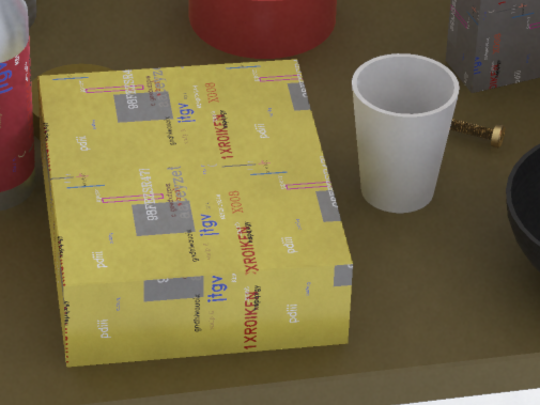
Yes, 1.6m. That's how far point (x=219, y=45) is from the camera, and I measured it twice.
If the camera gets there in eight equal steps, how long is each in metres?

0.2

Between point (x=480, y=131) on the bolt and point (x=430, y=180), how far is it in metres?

0.08

